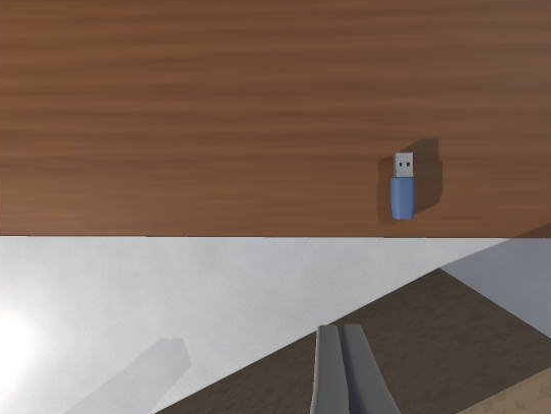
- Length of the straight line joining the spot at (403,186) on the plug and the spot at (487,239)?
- 5.4 centimeters
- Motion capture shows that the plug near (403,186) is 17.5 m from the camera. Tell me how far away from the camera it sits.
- 17.5 m can't be right. It looks like about 17.5 centimeters.
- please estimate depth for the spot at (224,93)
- 19 centimeters
